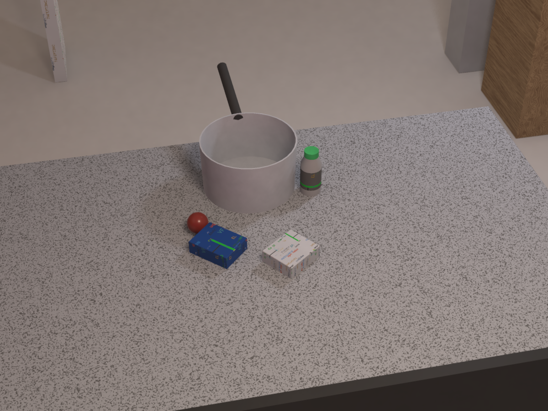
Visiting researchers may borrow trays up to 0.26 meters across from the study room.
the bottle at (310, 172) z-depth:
1.8 meters
